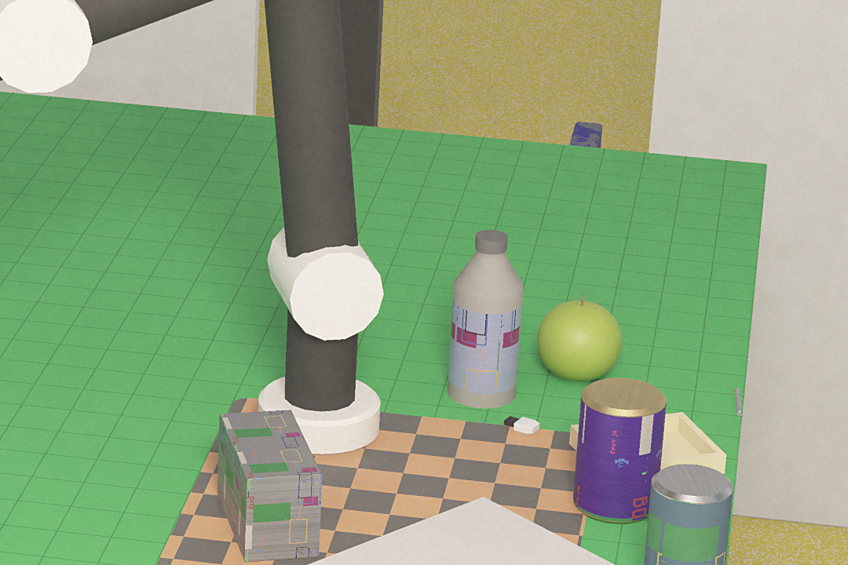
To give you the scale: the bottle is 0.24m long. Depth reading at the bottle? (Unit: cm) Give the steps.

Actual size ~ 24.0 cm, as given
Edge pixels: (480, 407), (491, 230)
Size in the image = sqrt((491 - 480)**2 + (407 - 230)**2) = 177 px
Focal length ~ 2990 px
Depth = focal length * actual size / size in the image = 2990 * 24.0 / 177 = 405.4 cm
